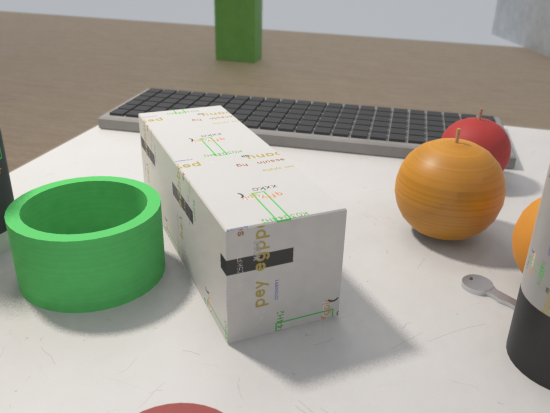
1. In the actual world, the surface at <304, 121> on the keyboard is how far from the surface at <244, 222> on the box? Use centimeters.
34.7 cm.
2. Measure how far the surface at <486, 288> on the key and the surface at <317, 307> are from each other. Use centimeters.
11.3 cm.
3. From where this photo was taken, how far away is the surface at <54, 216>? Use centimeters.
39 cm.
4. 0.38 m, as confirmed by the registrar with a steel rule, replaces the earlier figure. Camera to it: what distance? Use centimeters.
38 cm.
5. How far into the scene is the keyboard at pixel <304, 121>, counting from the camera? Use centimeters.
60.7 cm.
